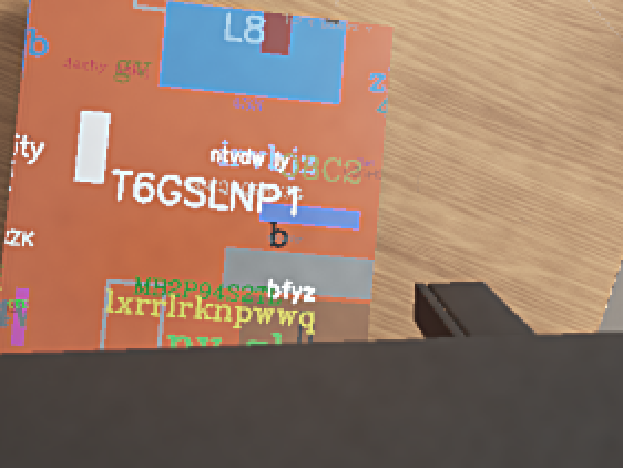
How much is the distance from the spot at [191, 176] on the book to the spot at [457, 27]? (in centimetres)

~14.4 cm

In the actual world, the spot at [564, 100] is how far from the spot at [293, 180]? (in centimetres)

~14 cm

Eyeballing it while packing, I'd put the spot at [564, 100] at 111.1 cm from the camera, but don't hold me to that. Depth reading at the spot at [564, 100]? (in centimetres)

~29.4 cm

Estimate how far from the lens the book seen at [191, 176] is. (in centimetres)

~24.3 cm

